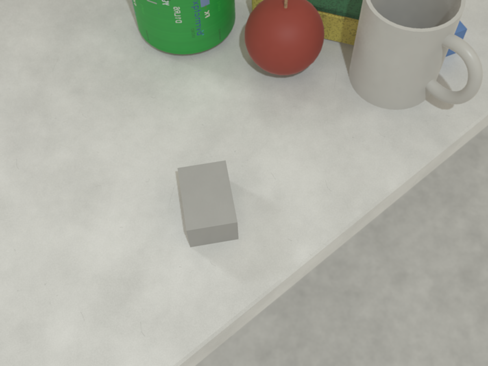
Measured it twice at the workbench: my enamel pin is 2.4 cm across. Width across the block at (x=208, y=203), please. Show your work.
Depth ≈ 41.3 cm
Opposite edges: (183, 207), (232, 199)
Size in the image = sqrt((232 - 183)^2 + (207 - 199)^2) = 50 px
Focal length ≈ 600 px
Real size = depth * size in the image / focal length = 41.3 * 50 / 600 = 3.4 cm
